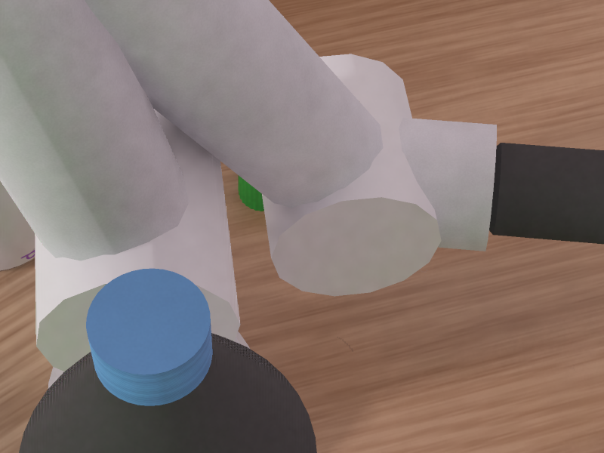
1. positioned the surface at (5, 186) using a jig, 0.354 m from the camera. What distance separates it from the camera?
0.354 m
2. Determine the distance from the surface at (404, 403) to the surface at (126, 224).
approx. 0.196 m
